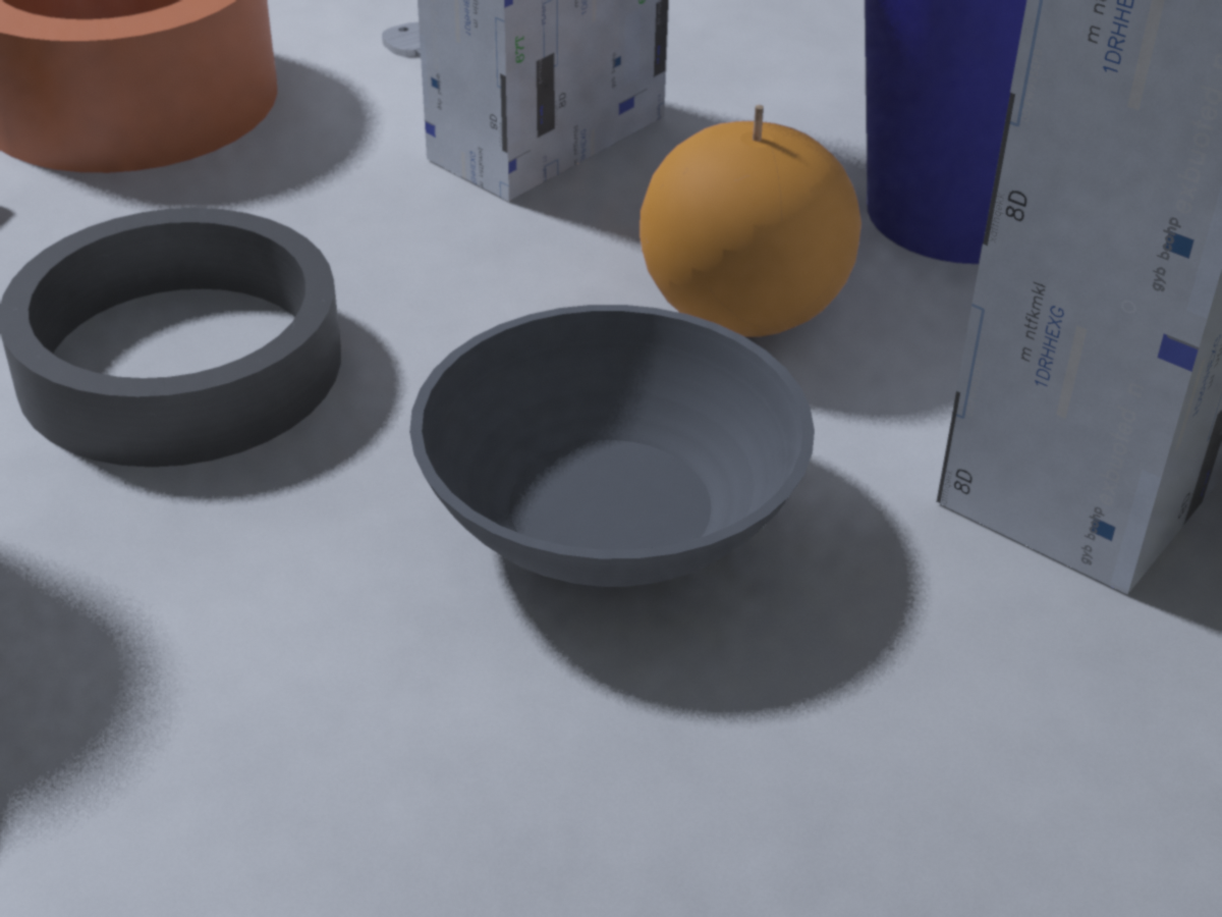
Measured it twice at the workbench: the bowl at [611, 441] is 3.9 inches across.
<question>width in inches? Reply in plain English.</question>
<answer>It's 3.9 inches.</answer>
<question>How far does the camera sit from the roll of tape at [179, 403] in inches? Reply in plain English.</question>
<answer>18.1 inches from the camera.</answer>
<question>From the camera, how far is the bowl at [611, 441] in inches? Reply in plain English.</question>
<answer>18.8 inches.</answer>
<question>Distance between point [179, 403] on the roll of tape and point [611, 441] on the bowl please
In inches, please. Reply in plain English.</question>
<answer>I get 4.5 inches.</answer>
